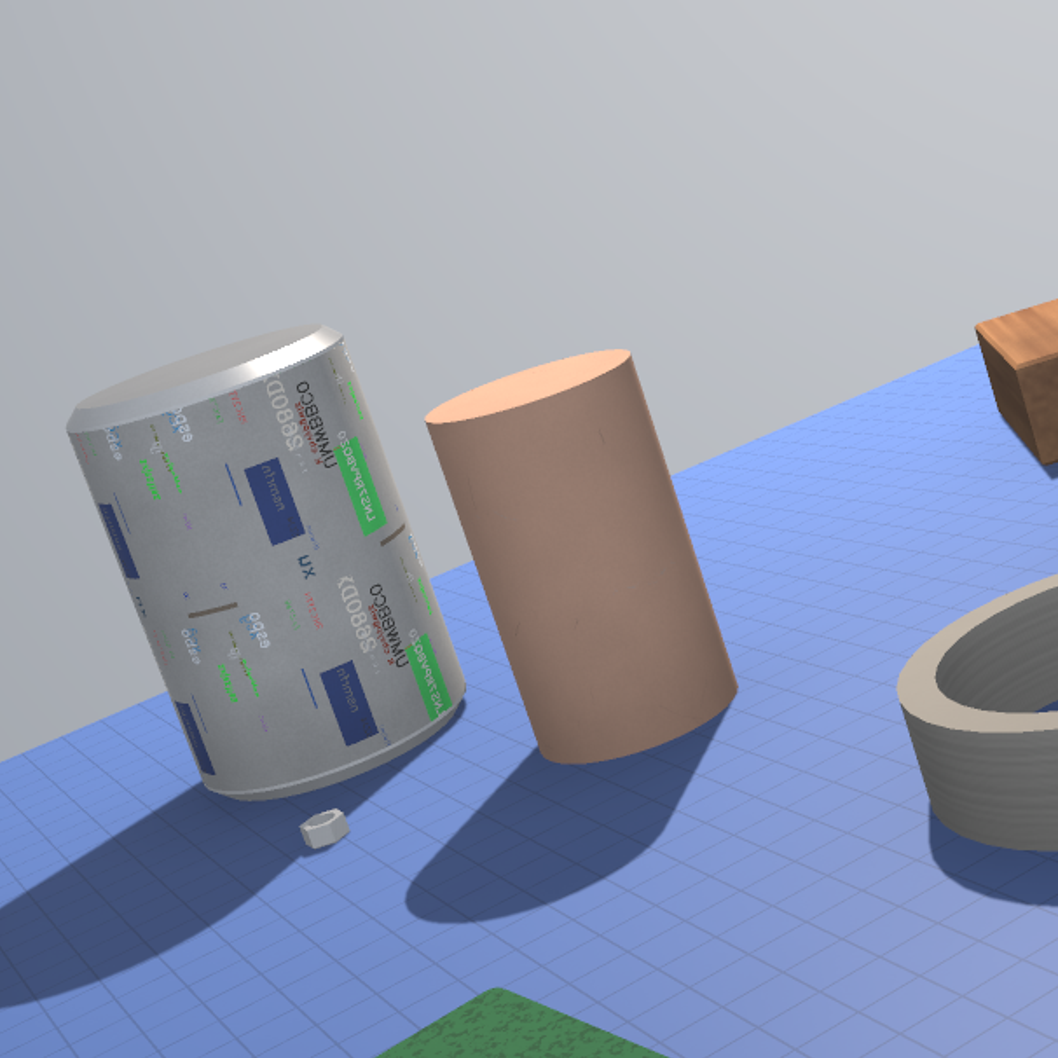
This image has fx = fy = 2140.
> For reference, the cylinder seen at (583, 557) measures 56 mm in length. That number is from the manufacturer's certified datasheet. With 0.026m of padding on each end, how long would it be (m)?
0.108
